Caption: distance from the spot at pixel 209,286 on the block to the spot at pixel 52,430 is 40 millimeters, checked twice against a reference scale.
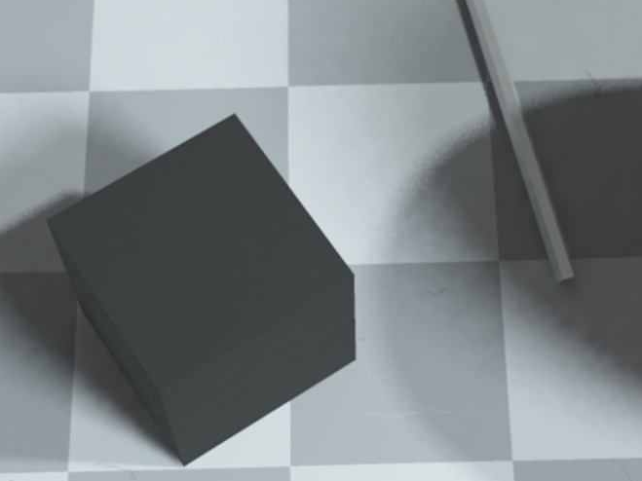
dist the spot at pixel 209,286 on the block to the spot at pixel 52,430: 40 millimeters
